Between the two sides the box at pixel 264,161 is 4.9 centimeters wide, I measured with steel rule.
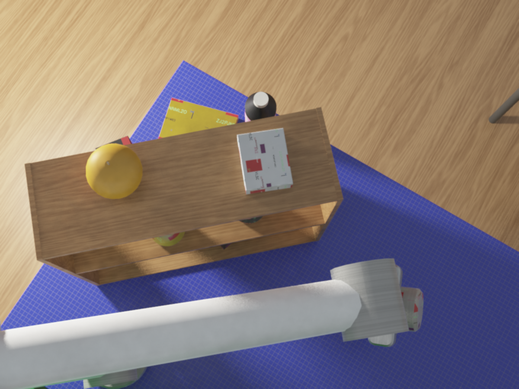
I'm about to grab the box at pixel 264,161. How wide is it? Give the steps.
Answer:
Real size = 4.9 cm (as stated)
Answer: 4.9 cm
